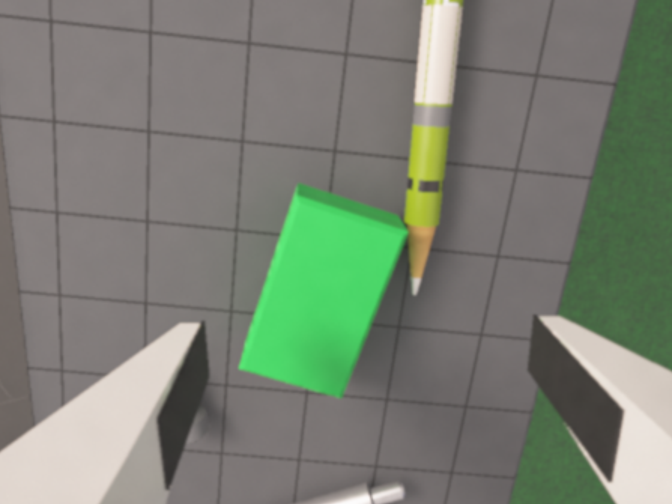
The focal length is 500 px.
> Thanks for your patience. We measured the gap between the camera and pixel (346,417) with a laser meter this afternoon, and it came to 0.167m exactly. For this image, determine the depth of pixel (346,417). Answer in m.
0.167m.
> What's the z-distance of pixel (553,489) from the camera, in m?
About 1.193m.
